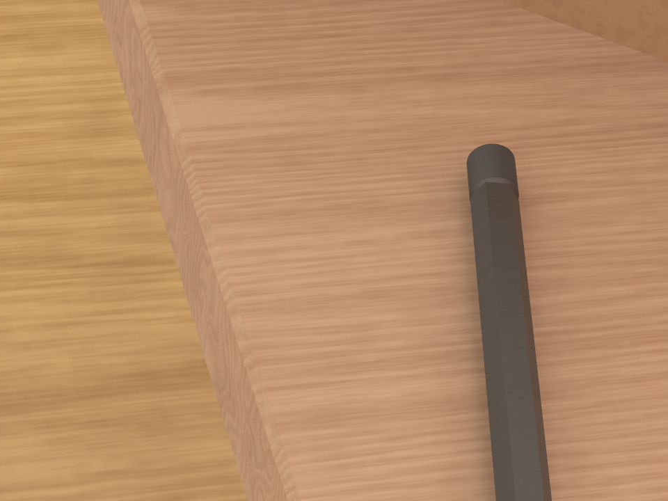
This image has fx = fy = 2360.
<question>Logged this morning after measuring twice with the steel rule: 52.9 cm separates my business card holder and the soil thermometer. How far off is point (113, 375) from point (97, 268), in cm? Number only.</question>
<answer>8.9</answer>
